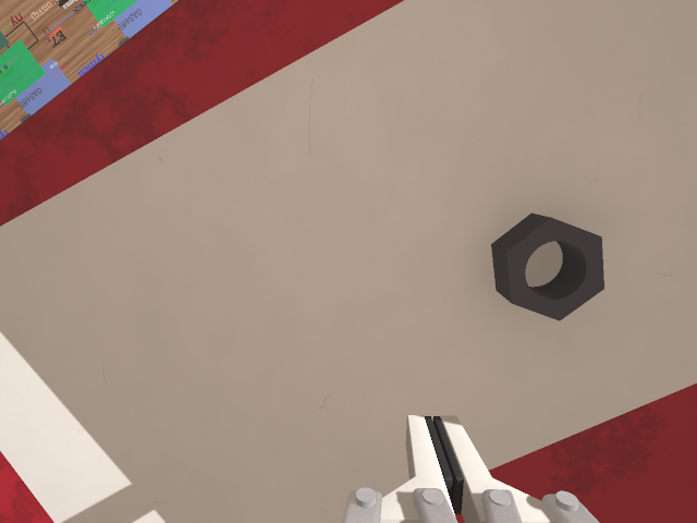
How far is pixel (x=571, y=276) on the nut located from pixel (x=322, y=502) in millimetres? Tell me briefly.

Around 168 mm.

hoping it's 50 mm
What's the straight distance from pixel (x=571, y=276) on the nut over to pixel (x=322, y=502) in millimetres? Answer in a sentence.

I get 168 mm.

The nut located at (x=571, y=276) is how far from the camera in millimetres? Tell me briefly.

About 185 mm.

